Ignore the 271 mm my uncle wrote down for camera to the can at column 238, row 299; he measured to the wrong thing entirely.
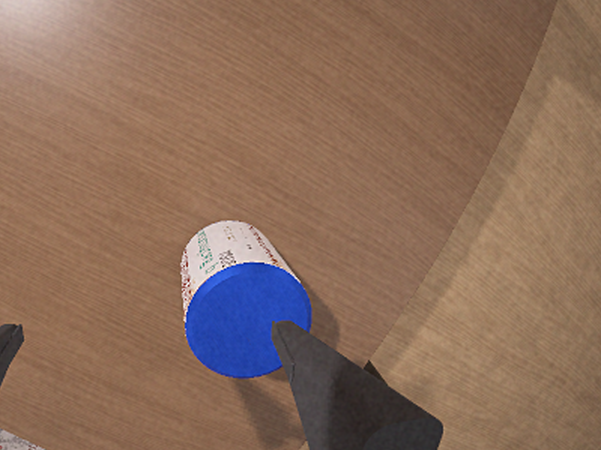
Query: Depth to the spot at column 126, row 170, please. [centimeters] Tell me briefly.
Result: The spot at column 126, row 170 is at a depth of 31.3 cm.
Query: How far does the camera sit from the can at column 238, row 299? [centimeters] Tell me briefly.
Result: Measured from the camera, the can at column 238, row 299 is 24.2 cm away.
